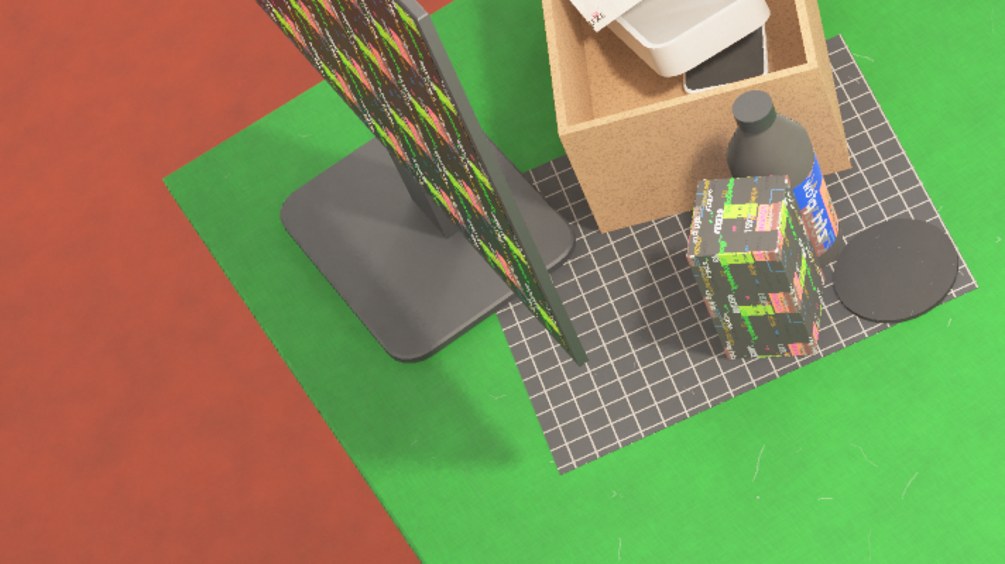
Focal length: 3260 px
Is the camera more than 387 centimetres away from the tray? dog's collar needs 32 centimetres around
no

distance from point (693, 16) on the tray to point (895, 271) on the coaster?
It's about 30 centimetres.

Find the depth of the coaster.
242 centimetres, roughly.

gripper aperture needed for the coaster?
Something like 9 centimetres.

